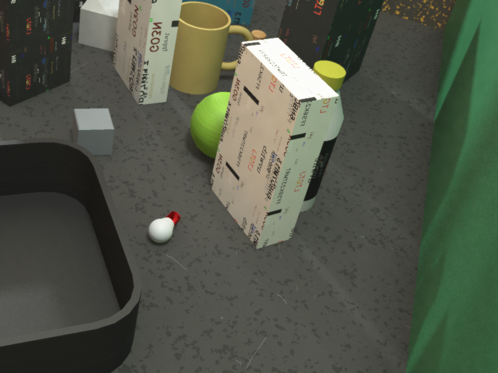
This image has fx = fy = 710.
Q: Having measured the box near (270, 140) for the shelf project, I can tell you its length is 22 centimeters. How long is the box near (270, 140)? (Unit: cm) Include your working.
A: Real size: about 22.0 cm (given)
No estimate is needed, so the answer is 22.0 cm.
